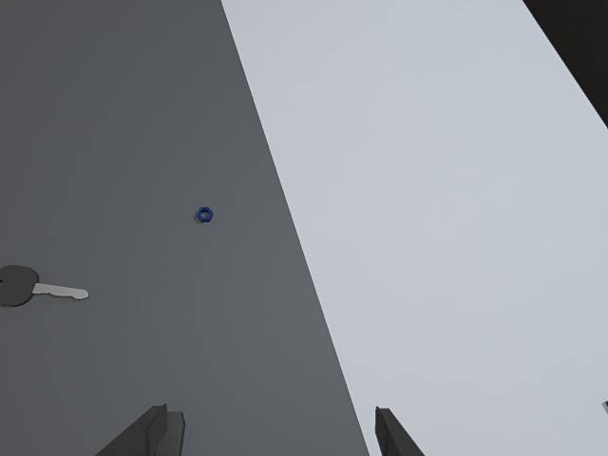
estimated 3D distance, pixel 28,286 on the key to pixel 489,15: 49.5 centimetres
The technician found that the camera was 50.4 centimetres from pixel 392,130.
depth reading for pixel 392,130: 50.4 centimetres
